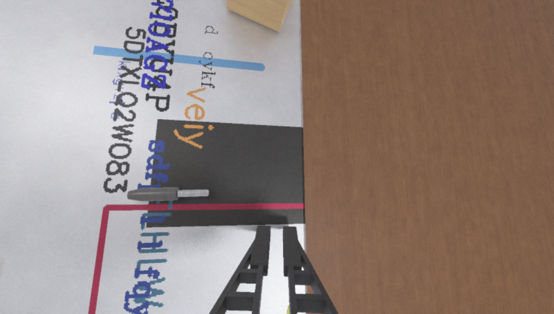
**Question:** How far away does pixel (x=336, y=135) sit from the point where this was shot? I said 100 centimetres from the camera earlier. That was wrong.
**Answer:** The camera is separated from pixel (x=336, y=135) by 103.5 centimetres.

